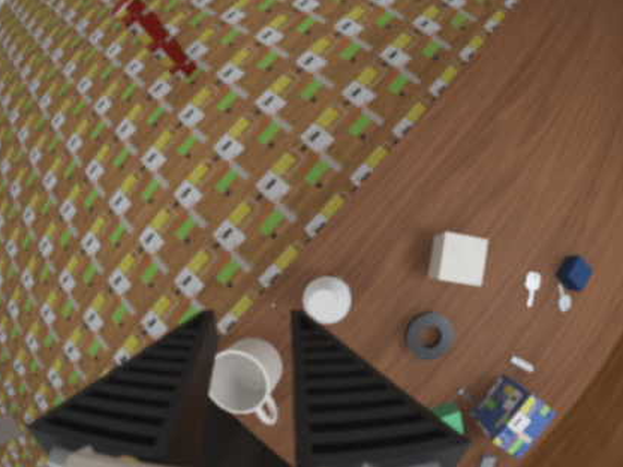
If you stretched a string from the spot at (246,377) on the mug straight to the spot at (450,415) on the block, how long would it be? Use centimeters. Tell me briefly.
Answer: Looks like 29.9 centimeters.
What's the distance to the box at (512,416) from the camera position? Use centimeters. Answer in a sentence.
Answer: That's 33.4 centimeters.
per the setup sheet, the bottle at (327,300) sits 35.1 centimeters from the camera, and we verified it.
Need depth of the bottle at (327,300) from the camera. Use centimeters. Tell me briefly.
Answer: Depth: 35.1 centimeters.
